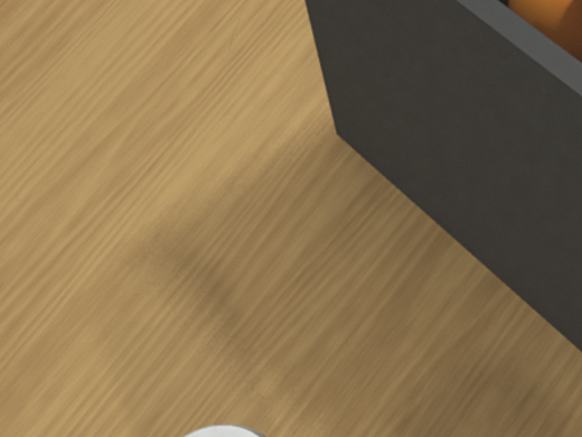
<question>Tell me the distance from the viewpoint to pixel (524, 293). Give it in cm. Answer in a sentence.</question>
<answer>The camera is 109.3 centimeters from pixel (524, 293).</answer>
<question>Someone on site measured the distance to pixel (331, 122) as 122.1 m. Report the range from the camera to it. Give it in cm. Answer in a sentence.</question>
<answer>That 122.1 m doesn't fit this picture. I'd estimate 122.1 centimeters.</answer>
